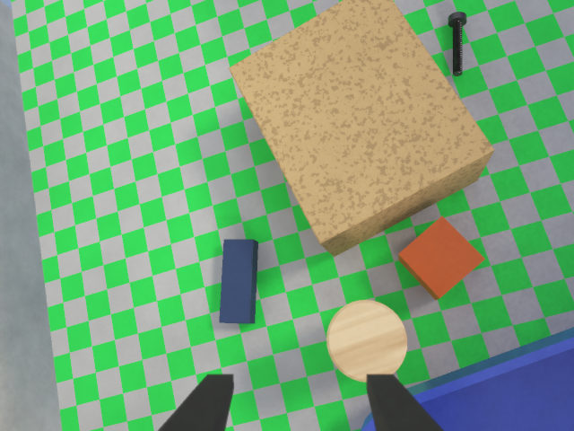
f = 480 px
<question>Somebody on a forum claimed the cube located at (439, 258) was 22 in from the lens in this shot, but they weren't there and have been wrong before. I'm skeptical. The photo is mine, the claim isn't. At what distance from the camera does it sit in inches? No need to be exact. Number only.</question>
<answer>10</answer>
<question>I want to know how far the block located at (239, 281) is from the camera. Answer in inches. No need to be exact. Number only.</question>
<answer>12</answer>
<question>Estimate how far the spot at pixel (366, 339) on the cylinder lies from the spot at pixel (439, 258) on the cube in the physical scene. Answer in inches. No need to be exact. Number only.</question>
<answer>3</answer>
